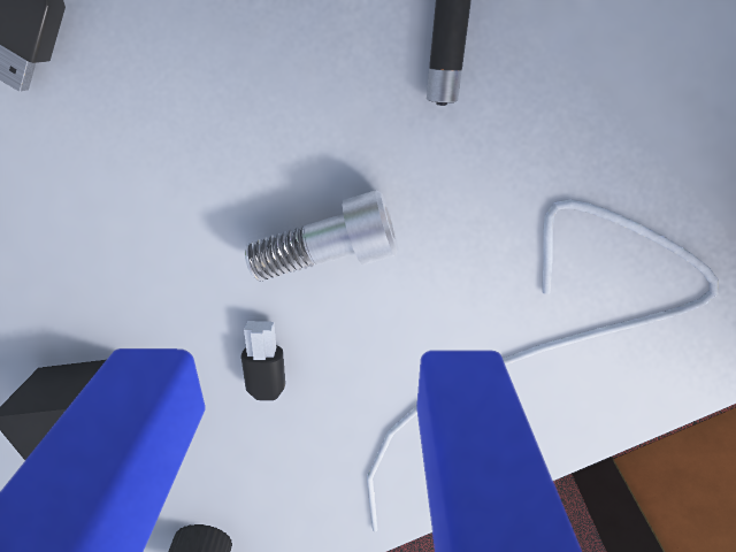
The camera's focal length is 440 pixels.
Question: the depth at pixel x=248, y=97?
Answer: Approximately 15 cm

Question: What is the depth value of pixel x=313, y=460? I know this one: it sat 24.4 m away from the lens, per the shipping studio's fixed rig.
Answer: That 24.4 m doesn't fit this picture. I'd estimate 24.4 cm.

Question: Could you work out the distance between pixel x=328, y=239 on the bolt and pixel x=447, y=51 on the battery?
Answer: Approximately 7.1 cm

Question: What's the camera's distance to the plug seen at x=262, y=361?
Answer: Approximately 19.3 cm

